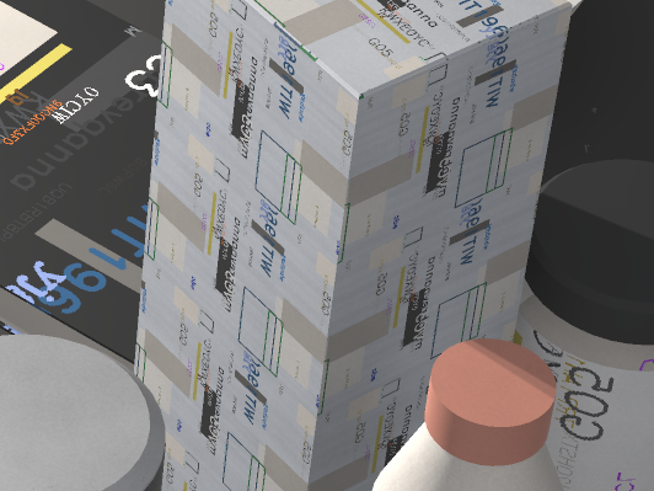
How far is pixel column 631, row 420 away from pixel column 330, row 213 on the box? 12.5 centimetres
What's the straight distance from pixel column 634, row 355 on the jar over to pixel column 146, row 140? 21.8 centimetres
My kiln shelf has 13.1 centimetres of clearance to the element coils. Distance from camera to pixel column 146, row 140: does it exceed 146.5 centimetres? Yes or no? No
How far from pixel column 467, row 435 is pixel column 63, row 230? 25.4 centimetres
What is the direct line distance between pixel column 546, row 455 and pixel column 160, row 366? 14.3 centimetres
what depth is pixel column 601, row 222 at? 100.1 centimetres
